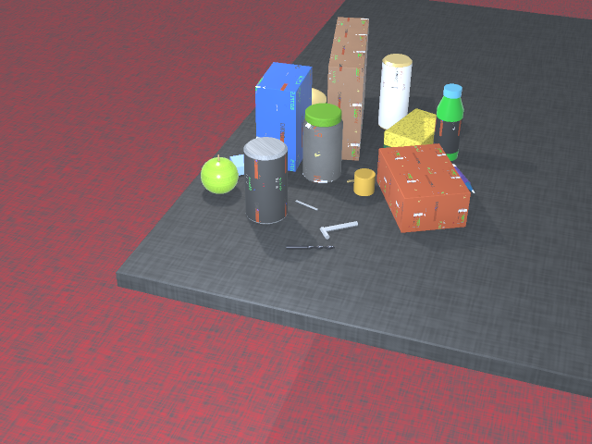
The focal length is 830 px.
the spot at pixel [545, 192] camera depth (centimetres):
136.3
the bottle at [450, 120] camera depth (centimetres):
140
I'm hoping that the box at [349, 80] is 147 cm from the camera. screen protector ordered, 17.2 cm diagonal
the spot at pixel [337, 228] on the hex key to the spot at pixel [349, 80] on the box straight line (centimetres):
26
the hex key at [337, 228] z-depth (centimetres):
126.9
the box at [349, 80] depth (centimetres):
136.1
